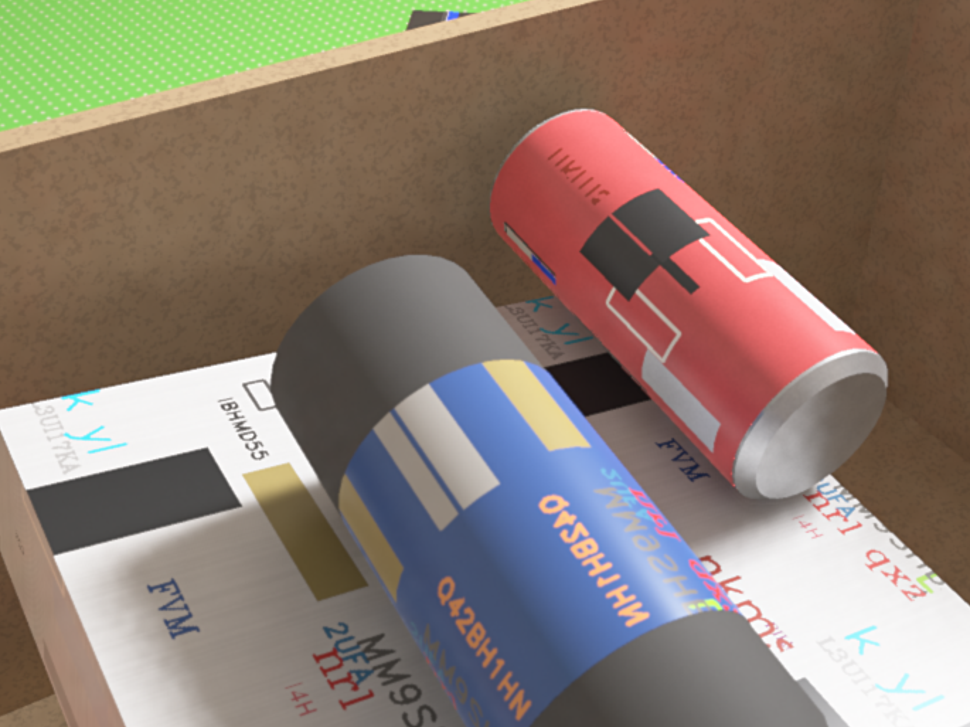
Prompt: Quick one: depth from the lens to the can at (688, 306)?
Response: Approximately 378 mm

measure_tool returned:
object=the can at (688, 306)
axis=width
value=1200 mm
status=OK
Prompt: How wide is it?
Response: Roughly 51 mm. The 1200 mm figure must have the wrong number or unit.

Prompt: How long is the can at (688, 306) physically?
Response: Approximately 138 mm

